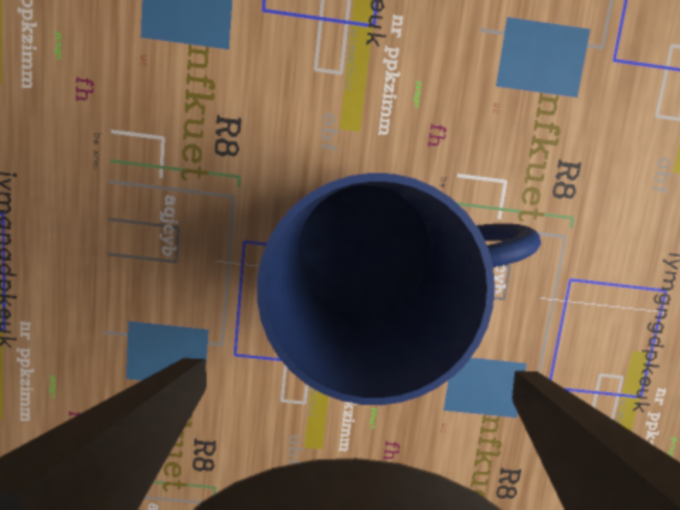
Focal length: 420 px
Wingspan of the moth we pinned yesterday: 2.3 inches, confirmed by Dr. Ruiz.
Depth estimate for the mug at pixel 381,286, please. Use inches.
10.6 inches
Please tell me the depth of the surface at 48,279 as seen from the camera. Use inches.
10.9 inches
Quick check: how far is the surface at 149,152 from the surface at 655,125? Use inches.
12.3 inches
